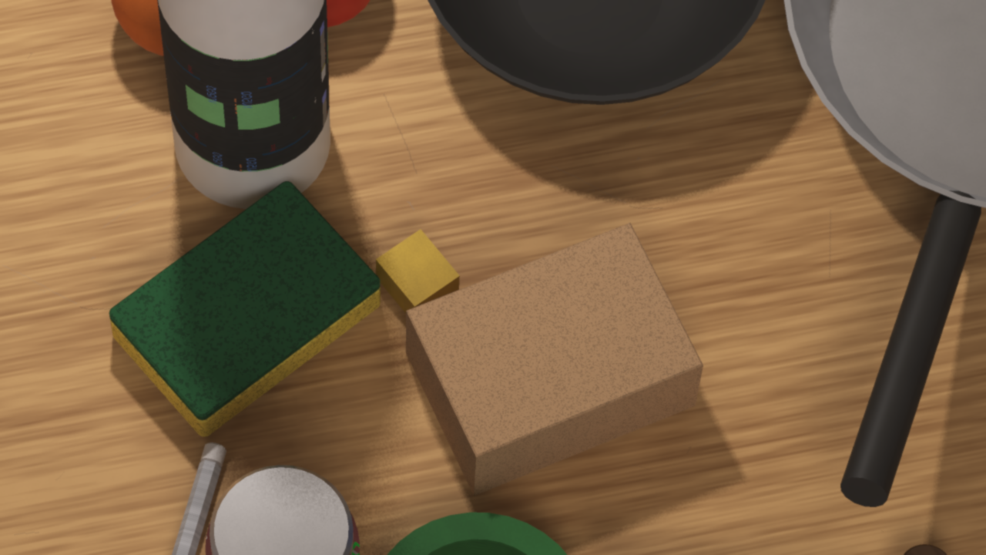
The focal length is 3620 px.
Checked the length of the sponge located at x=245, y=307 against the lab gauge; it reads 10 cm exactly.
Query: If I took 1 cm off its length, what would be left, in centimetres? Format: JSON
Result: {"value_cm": 9}
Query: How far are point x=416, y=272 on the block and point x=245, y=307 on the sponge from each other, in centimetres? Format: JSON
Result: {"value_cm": 7}
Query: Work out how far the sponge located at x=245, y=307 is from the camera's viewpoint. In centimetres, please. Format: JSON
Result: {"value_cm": 151}
